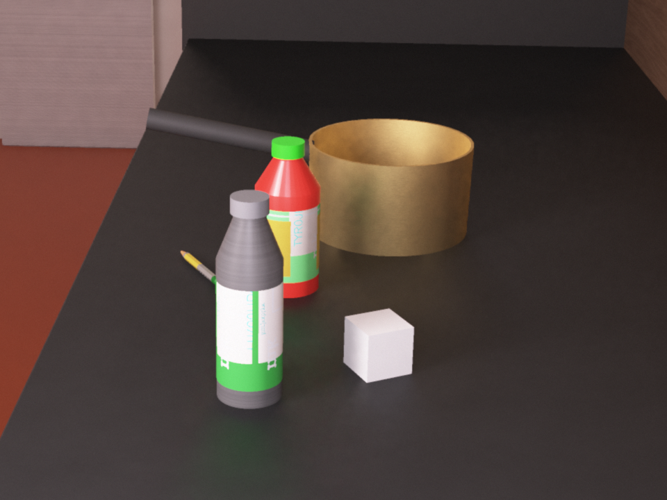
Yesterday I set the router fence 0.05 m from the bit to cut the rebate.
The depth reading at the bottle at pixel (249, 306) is 1.06 m.
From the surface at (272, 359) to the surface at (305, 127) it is 0.78 m.
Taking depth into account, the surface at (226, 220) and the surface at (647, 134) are 0.64 m apart.
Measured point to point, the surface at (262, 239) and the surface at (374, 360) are 0.15 m apart.
